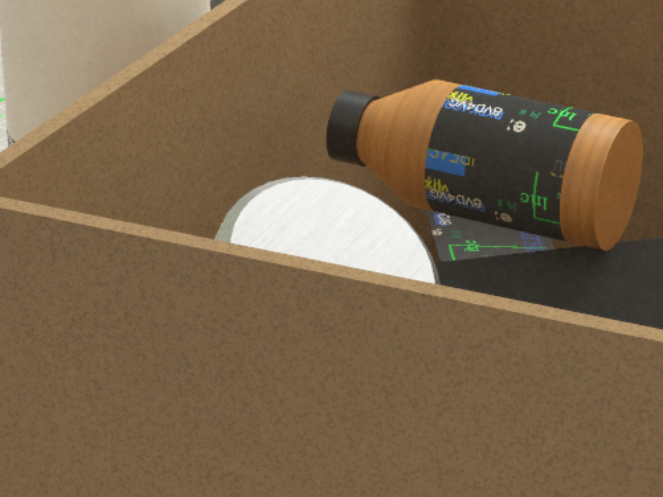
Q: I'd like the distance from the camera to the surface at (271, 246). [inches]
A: Depth: 38.9 inches.
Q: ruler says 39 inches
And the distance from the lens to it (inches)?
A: Depth: 39 inches.
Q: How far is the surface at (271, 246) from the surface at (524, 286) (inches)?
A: 6.2 inches
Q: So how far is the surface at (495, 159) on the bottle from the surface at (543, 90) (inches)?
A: Straight line: 8 inches.
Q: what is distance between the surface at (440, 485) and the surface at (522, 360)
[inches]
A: It comes to 2.4 inches.
